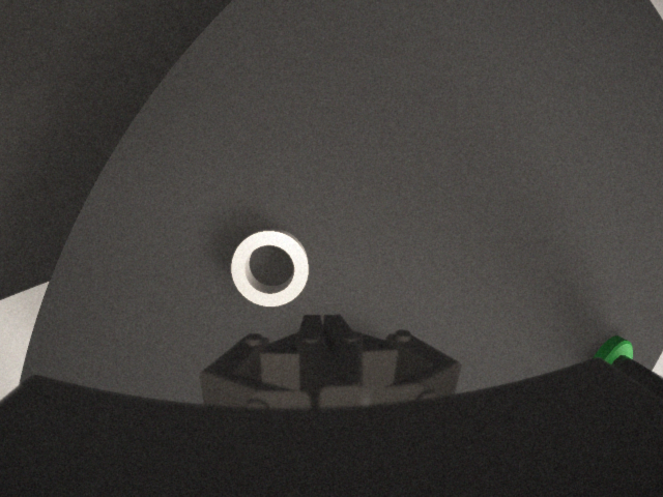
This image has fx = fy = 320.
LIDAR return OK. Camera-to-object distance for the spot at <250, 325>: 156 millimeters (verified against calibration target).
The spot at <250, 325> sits 156 millimeters from the camera.
